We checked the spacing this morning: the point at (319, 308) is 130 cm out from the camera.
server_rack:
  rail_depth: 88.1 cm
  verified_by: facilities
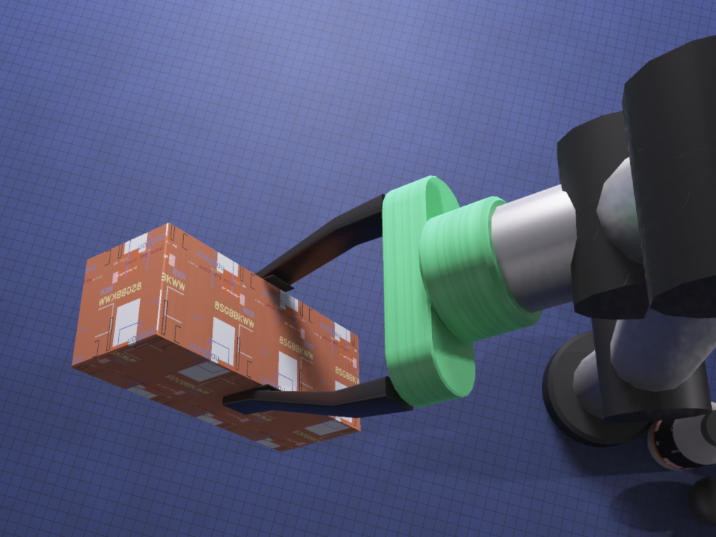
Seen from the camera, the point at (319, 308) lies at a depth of 130 cm.
